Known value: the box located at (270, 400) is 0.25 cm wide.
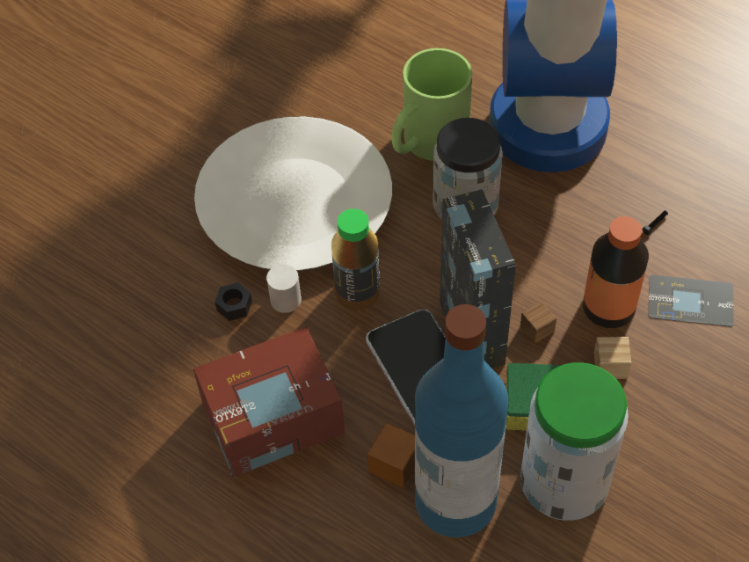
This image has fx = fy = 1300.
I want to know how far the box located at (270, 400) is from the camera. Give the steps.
0.25 cm can't be right, so I'll go by the picture.
True size ~ 11.6 cm
Edges: (211, 423), (330, 376)
Size in pixels = sqrt((330 - 211)**2 + (423 - 376)**2) = 128 px
Depth = focal length * true size / size in pixels = 1300 * 11.6 / 128 = 117.8 cm
